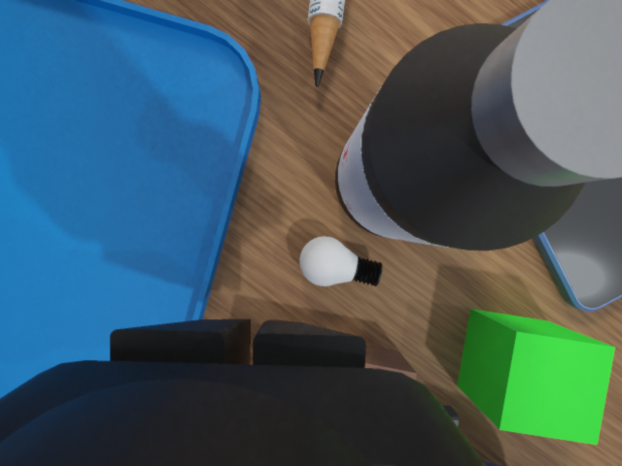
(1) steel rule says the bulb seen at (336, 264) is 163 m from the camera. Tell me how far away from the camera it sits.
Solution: About 163 mm, going by the photo. Is 163 m a typo?
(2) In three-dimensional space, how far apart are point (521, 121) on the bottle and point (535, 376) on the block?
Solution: 131 mm
